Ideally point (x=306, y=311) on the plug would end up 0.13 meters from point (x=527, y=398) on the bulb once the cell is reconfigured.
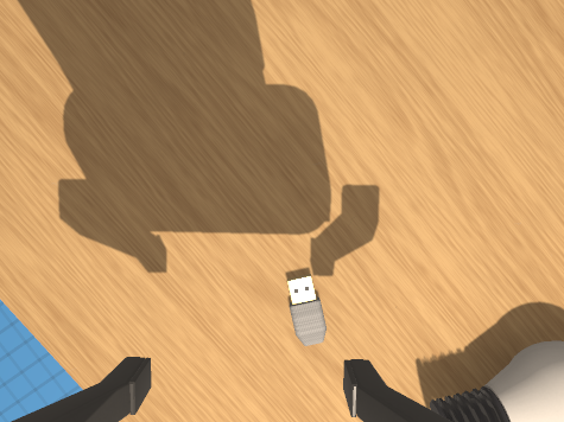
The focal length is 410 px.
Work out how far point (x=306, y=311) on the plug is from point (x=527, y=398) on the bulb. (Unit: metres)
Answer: Estimated: 0.1 meters.
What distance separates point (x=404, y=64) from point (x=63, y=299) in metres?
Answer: Looks like 0.2 meters.
